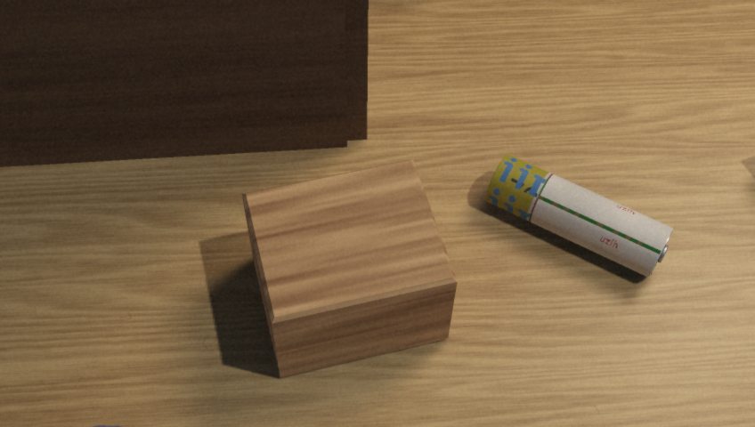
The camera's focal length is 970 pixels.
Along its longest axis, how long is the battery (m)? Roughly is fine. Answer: 0.07
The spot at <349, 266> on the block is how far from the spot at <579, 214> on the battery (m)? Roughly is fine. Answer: 0.1
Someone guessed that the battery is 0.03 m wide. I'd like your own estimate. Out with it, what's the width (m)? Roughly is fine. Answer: 0.02
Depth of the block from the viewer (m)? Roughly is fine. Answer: 0.33
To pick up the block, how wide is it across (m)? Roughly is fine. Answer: 0.06
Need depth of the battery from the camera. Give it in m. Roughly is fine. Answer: 0.37
